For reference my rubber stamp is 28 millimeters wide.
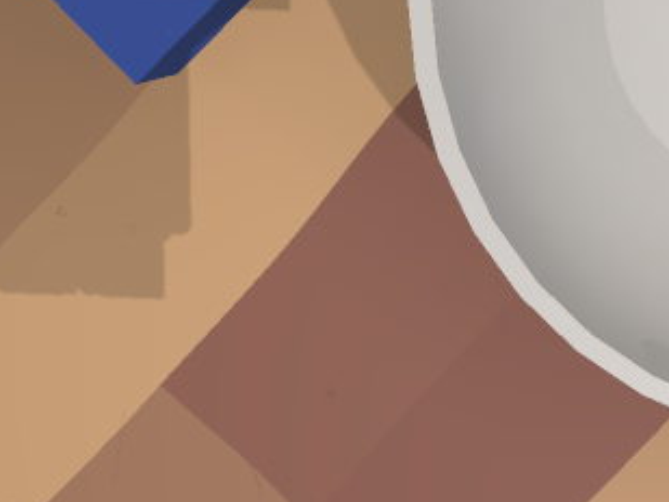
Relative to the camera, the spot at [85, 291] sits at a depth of 217 millimeters.
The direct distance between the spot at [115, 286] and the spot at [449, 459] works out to 64 millimeters.
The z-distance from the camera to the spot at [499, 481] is 217 millimeters.
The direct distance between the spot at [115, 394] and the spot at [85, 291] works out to 19 millimeters.
